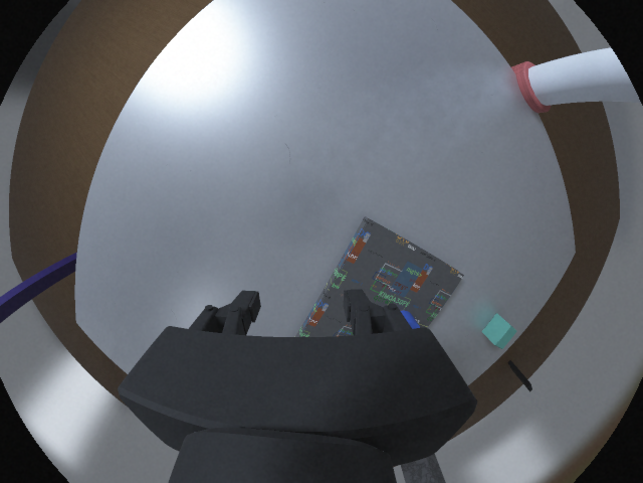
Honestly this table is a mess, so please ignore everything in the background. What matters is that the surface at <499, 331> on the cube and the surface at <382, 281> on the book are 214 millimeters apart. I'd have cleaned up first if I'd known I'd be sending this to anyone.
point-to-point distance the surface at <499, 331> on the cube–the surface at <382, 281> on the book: 214 millimeters.
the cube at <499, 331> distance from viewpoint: 211 millimeters.
